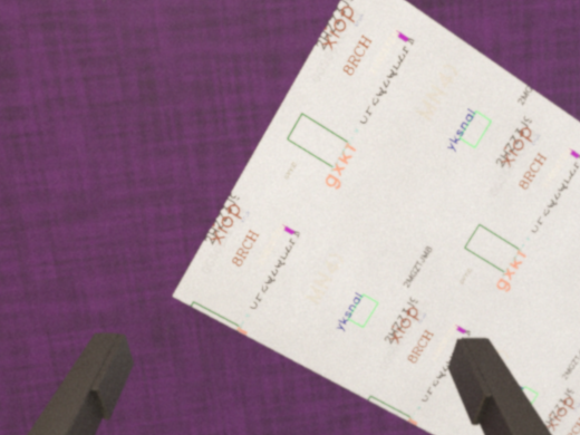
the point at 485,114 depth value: 23.2 cm
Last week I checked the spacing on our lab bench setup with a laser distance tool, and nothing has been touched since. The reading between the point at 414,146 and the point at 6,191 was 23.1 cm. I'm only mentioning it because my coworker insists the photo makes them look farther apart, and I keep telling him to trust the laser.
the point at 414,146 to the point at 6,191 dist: 23.1 cm
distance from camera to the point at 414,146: 23 cm
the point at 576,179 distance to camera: 24.1 cm
